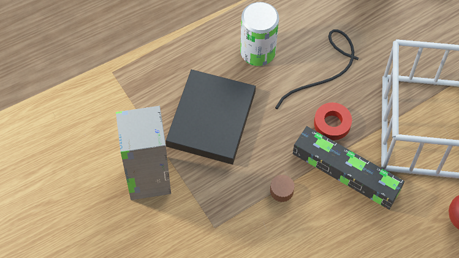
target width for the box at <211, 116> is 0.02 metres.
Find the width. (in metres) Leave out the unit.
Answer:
0.12
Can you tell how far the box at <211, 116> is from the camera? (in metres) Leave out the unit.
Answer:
1.63
